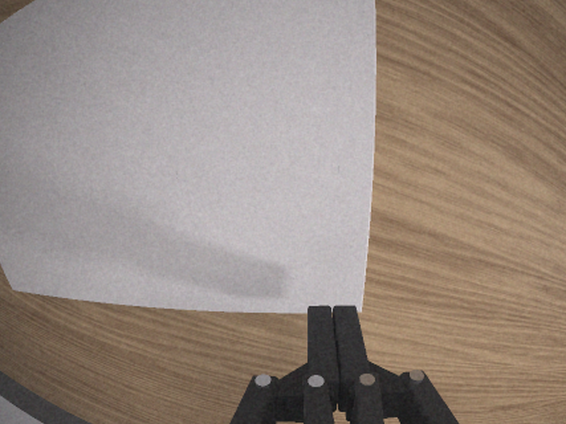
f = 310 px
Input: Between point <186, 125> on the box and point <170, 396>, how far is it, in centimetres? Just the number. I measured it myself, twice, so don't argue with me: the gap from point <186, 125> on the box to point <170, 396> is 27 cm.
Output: 27
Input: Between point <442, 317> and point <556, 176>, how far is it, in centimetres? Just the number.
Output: 12.8
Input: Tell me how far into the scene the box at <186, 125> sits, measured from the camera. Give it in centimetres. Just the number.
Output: 12.6
